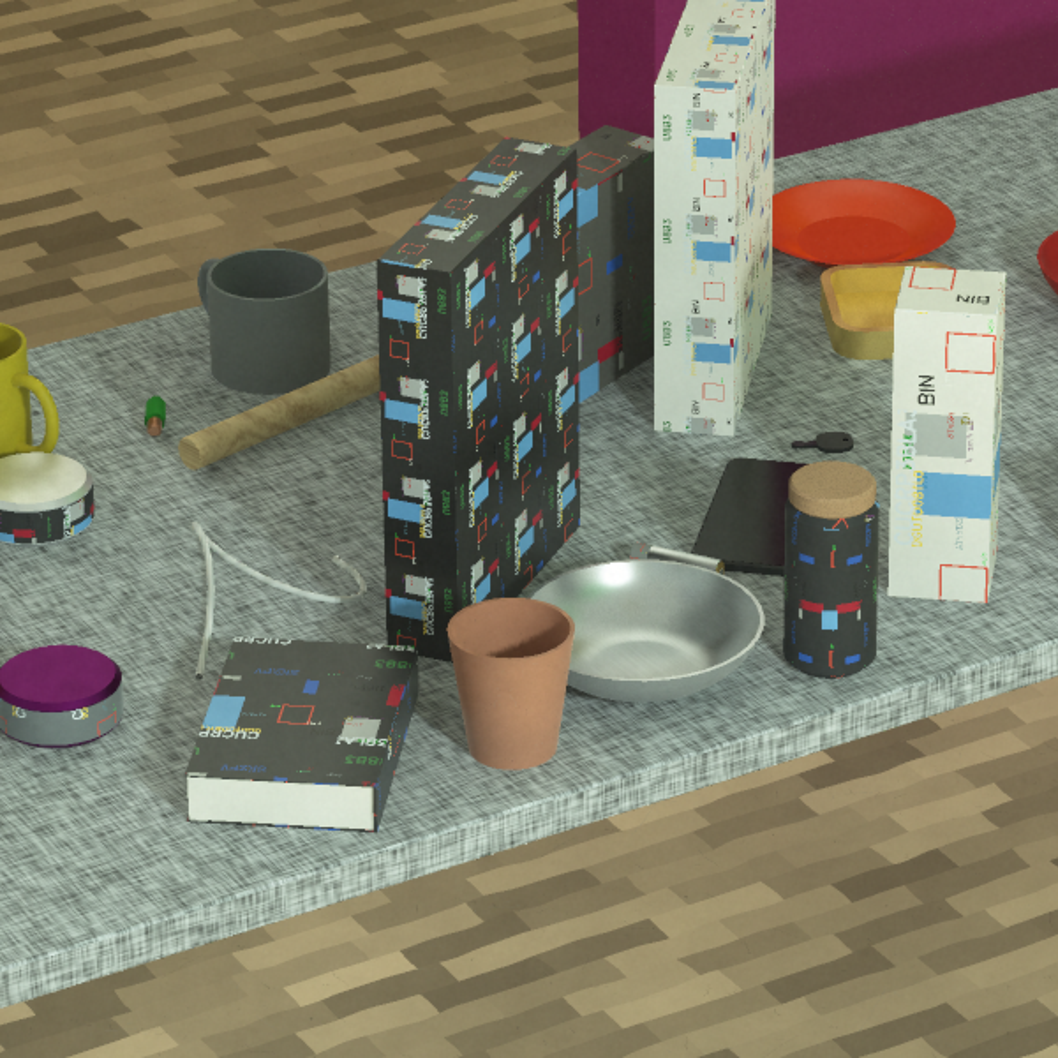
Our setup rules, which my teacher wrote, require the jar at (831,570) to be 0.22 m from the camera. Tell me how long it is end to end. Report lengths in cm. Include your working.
Distance: about 365.7 cm
Edge pixels: (829, 678), (833, 461)
Apparent size = sqrt((833 - 829)^2 + (678 - 461)^2) = 217 px
Focal length: about 5450 px
Real size = distance * apparent size / focal length = 365.7 * 217 / 5450 = 14.6 cm
